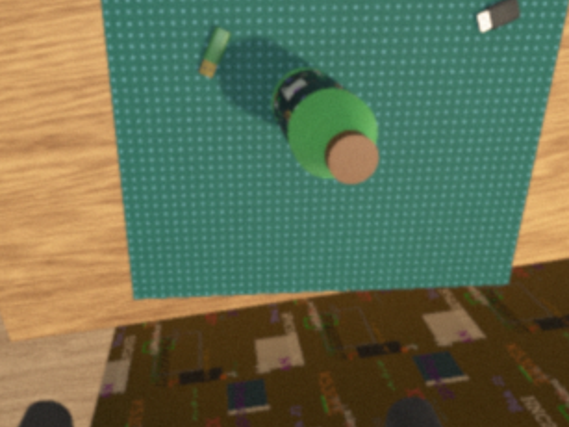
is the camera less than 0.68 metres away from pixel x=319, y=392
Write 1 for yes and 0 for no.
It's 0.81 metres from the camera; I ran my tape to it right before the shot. 0
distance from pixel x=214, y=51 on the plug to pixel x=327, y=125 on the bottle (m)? approx. 0.16 metres
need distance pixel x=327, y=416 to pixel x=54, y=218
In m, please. approx. 0.47 metres
